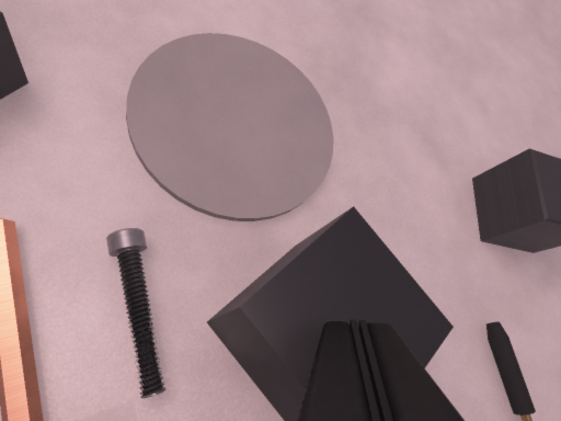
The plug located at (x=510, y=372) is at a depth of 16.9 cm.
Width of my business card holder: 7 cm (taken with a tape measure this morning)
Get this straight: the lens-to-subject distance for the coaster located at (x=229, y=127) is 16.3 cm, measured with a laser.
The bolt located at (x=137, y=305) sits 12.3 cm from the camera.
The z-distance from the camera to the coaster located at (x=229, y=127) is 16.3 cm.
